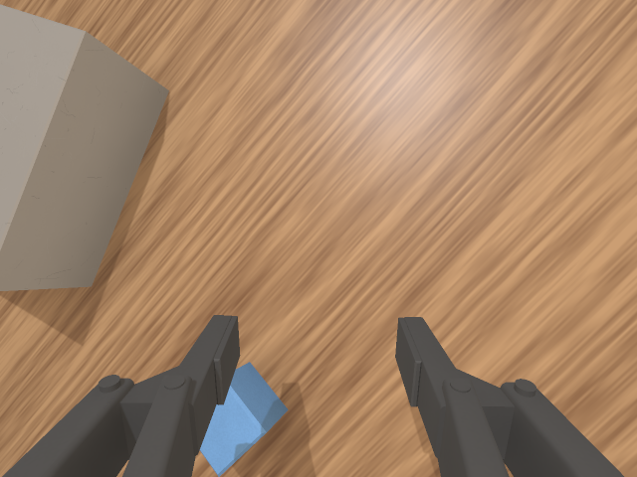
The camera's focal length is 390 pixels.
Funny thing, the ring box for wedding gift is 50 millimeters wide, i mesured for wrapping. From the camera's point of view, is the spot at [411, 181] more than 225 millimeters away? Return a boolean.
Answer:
false
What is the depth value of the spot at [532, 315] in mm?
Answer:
162
